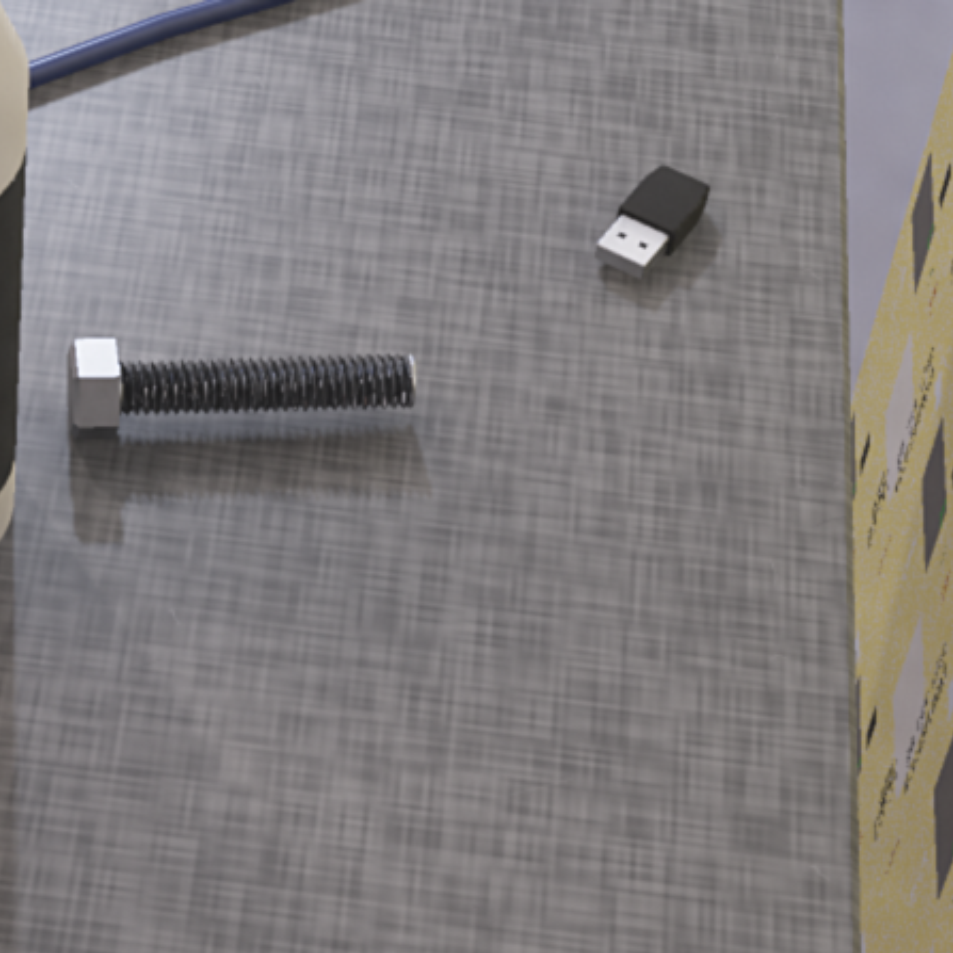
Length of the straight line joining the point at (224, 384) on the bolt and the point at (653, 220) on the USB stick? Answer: 115 millimetres
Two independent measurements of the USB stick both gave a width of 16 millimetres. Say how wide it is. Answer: 16 millimetres
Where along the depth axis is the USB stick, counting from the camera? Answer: 775 millimetres
